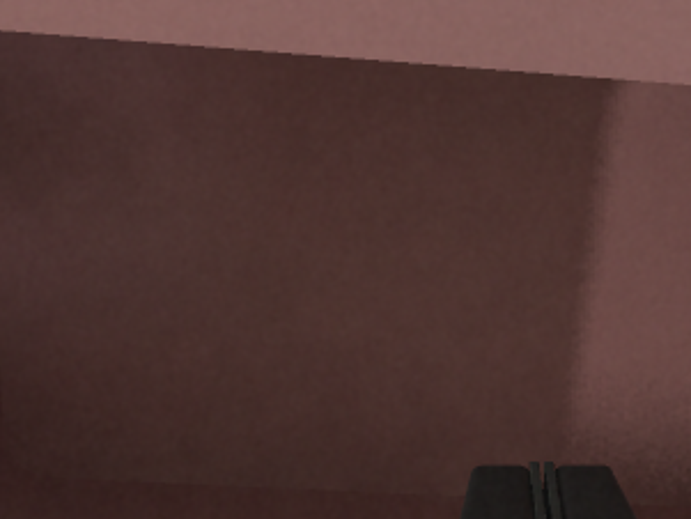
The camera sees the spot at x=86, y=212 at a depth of 16 cm.
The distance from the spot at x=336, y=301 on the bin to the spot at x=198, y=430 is 3 cm.
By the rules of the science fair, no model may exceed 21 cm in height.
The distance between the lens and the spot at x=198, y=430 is 17 cm.
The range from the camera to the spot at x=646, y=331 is 16 cm.
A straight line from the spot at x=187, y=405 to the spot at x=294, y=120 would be 5 cm long.
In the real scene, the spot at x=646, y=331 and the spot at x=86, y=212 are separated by 9 cm, point to point.
